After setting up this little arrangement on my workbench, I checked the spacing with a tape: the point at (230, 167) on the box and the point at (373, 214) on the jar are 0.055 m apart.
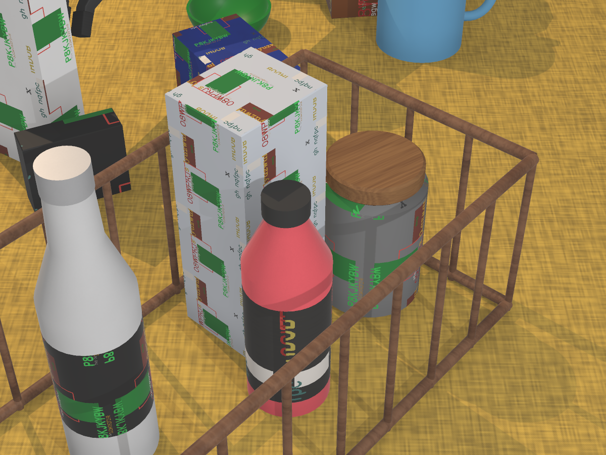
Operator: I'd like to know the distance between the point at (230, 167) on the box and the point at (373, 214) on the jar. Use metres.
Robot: I get 0.055 m.
